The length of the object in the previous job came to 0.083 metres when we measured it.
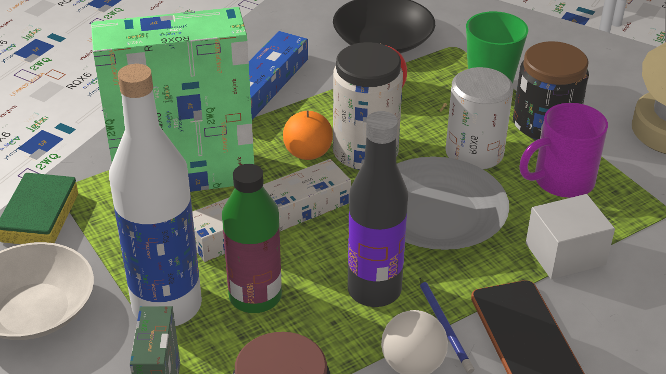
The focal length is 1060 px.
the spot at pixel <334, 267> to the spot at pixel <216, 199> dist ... 0.18 metres
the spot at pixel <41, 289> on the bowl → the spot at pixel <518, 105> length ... 0.63 metres
